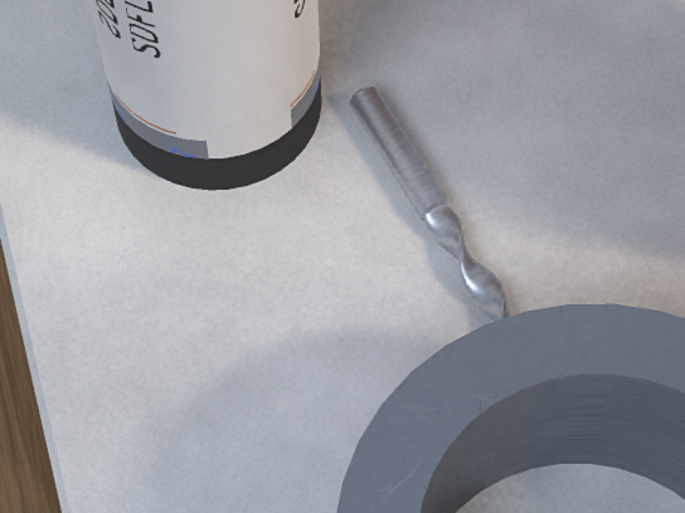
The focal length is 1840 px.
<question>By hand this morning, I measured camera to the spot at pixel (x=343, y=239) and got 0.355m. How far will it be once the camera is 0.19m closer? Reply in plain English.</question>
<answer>Going by the figure you gave, it's 0.165m.</answer>
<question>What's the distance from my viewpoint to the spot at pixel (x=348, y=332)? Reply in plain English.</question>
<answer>The spot at pixel (x=348, y=332) is at a depth of 0.345m.</answer>
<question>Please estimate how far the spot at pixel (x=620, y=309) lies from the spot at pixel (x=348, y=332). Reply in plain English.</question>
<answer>The 3D distance between the spot at pixel (x=620, y=309) and the spot at pixel (x=348, y=332) comes to 0.061m.</answer>
